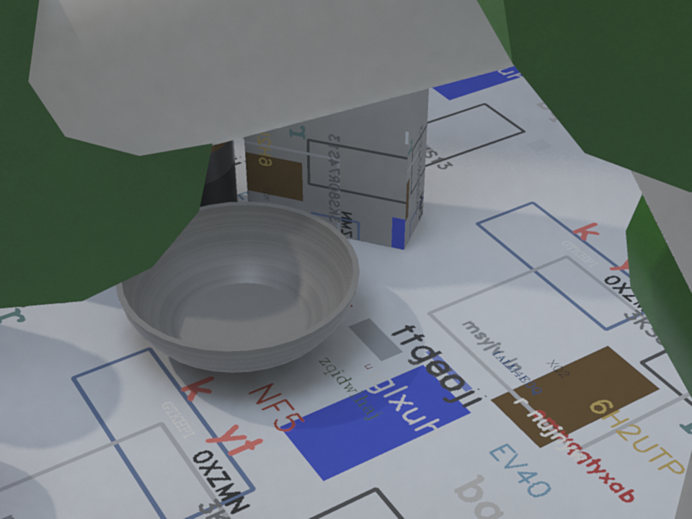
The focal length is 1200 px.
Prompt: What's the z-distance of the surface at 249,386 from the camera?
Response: 56.5 cm

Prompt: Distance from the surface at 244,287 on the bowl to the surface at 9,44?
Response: 36.1 cm

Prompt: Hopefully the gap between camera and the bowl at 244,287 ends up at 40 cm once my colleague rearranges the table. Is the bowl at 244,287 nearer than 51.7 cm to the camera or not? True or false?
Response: false

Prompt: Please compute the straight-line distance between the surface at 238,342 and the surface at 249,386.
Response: 2.8 cm

